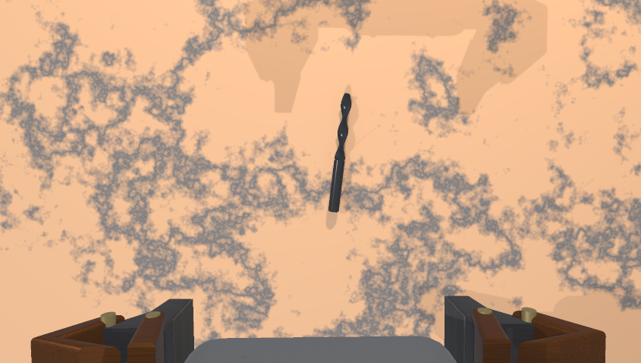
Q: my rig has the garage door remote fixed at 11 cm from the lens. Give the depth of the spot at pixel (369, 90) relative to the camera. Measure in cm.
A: 25.7 cm
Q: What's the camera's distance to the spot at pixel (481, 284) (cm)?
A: 26.3 cm
